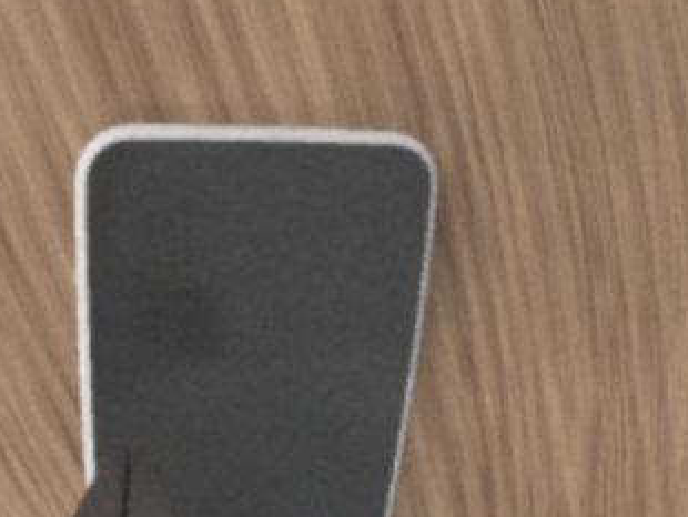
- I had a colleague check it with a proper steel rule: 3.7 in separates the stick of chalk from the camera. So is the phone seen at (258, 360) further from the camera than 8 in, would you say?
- No
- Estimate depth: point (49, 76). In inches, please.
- Close to 4.7 in.
